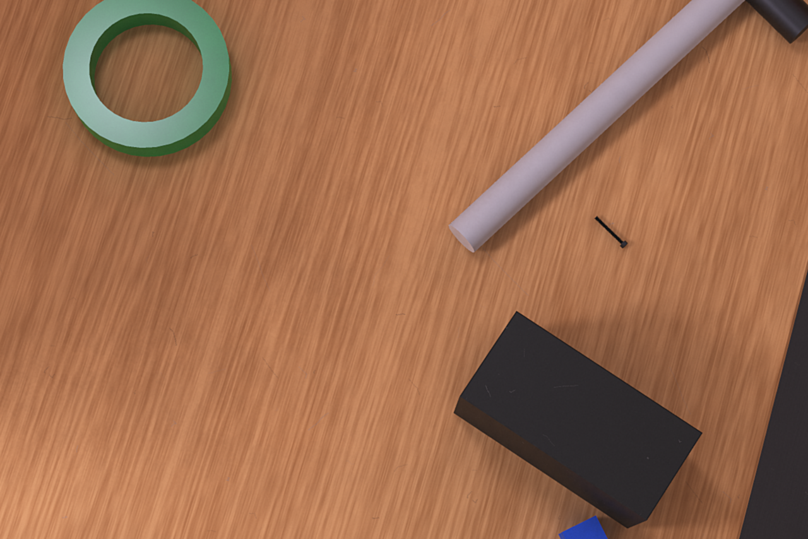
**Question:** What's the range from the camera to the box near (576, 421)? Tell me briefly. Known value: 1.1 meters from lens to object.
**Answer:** 1.1 meters, as you mentioned.

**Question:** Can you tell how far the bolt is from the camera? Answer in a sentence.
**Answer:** That's 1.208 meters.

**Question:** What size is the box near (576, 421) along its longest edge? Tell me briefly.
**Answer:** 0.131 meters end to end.

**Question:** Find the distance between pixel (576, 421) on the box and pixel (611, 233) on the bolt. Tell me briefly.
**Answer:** 0.16 meters

